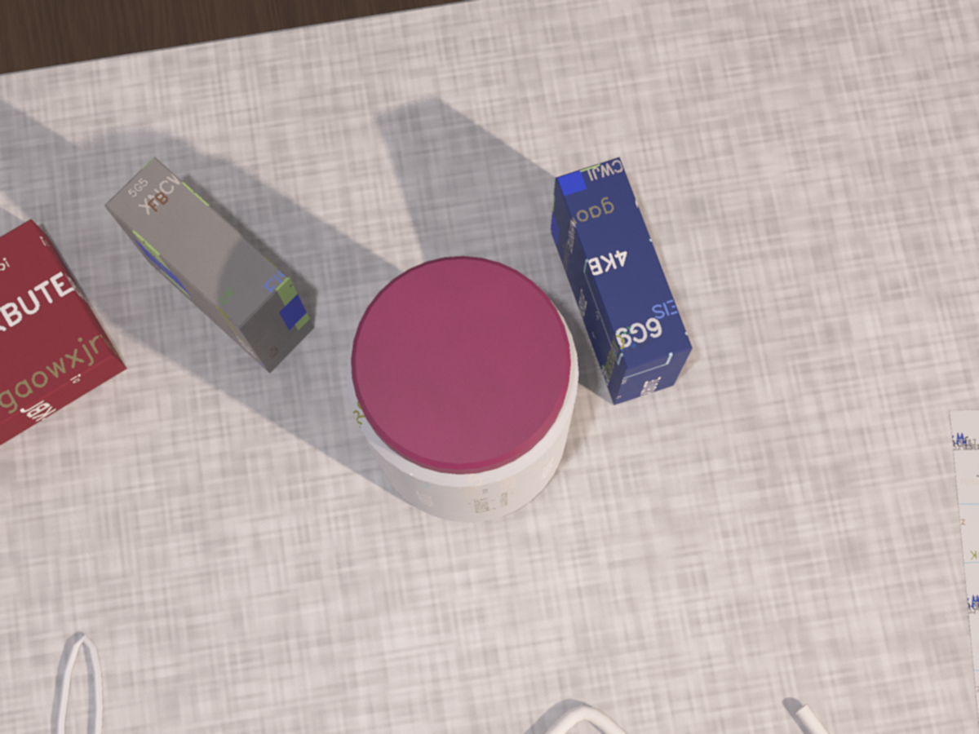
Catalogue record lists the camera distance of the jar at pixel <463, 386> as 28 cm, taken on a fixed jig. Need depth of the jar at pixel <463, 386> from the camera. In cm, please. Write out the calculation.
Depth = 28.0 cm (your figure)
No estimate is needed, so the answer is 28.0 cm.
